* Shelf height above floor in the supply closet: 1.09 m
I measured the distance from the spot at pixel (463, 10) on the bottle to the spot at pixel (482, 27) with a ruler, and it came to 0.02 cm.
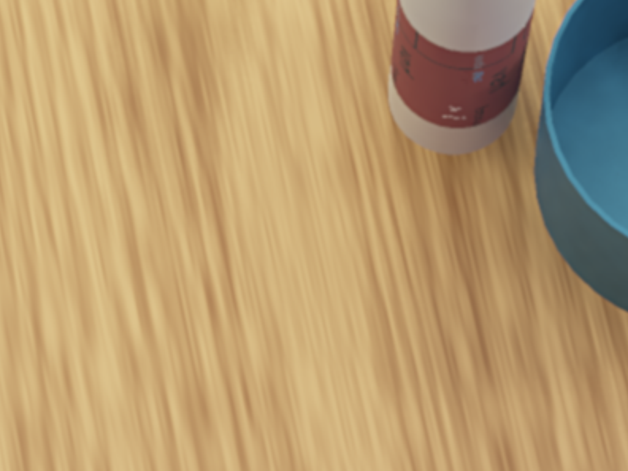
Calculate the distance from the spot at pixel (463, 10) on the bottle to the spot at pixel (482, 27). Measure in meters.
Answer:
That 0.02 cm doesn't fit this picture. I'd estimate 0.02 m.
